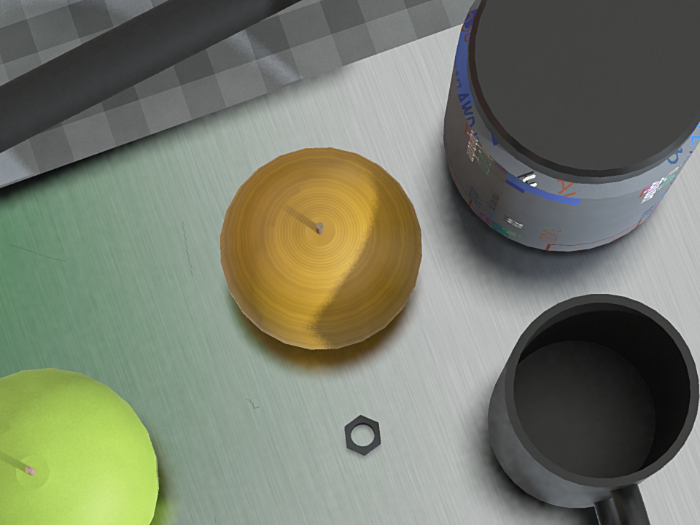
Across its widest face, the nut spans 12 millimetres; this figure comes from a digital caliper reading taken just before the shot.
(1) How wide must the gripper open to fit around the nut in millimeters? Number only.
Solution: 12
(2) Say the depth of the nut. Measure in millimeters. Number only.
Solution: 862
